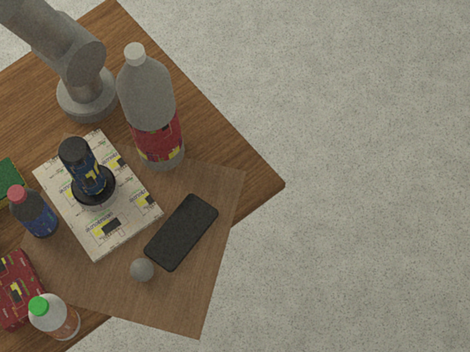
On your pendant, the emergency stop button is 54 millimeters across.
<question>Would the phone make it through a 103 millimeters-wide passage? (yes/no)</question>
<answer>yes</answer>
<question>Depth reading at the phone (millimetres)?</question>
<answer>1086 millimeters</answer>
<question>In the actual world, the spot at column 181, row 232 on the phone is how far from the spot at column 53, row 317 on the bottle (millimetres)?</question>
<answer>281 millimeters</answer>
